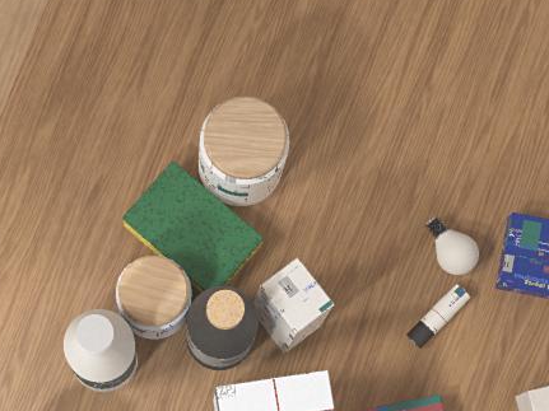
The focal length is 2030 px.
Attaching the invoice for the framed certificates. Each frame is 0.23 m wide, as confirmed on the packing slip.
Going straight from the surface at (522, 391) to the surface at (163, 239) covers 0.35 m.
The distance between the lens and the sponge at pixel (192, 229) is 1.82 m.
